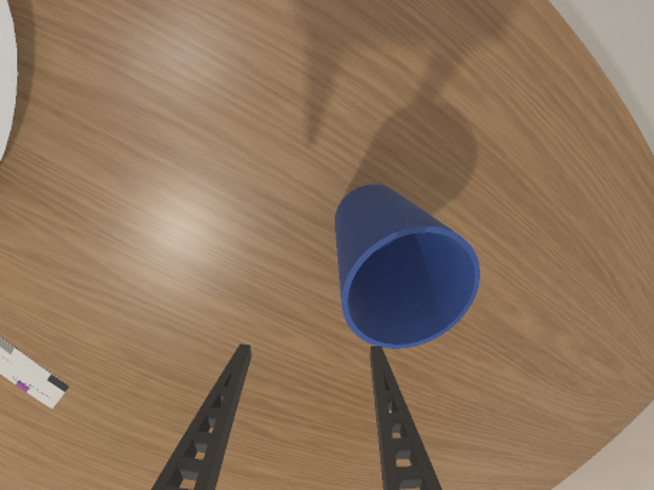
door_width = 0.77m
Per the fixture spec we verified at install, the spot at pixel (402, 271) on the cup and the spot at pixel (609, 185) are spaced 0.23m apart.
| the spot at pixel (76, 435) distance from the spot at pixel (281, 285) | 0.329m |
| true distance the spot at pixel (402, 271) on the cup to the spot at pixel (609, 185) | 0.23m |
